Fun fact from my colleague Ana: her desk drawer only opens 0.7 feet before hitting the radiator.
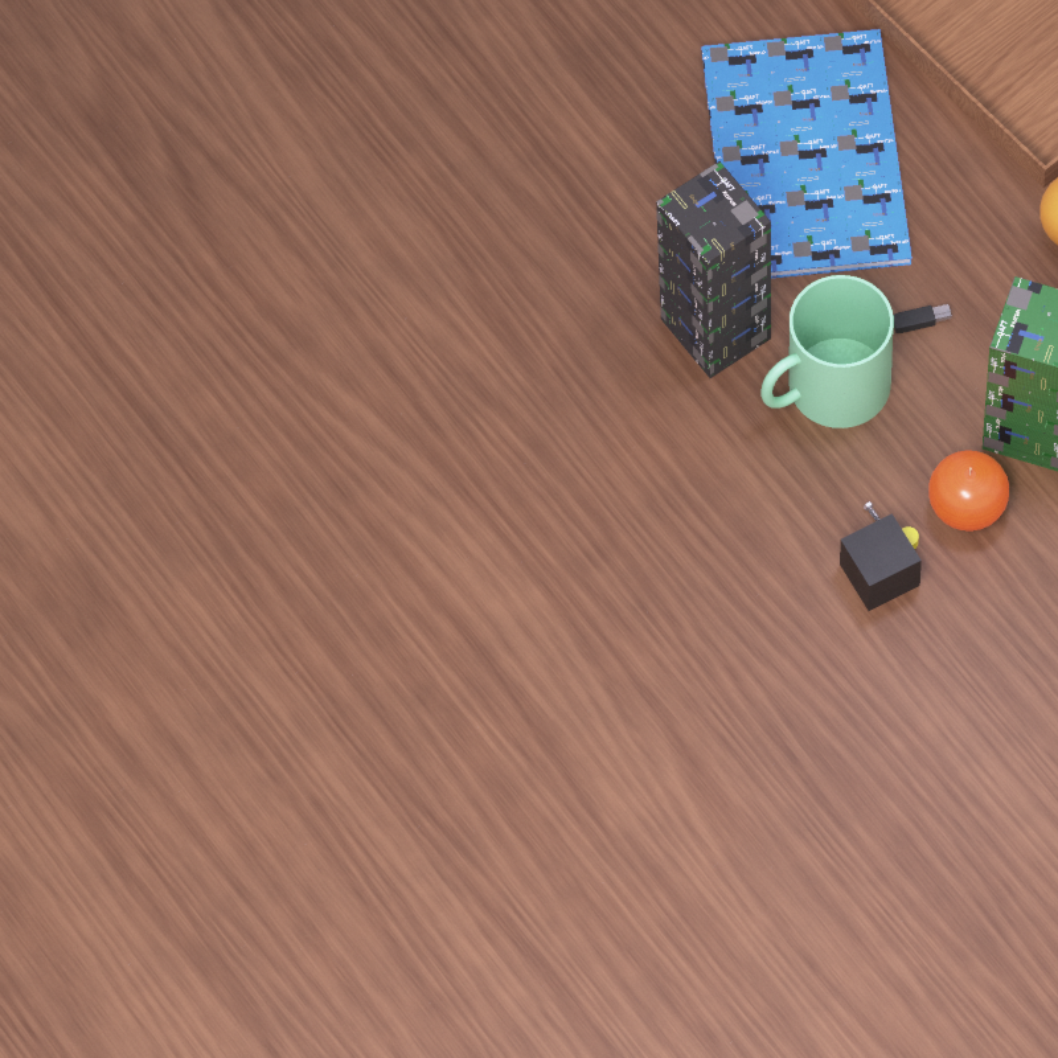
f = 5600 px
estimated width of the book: 0.5 feet
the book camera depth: 16.4 feet
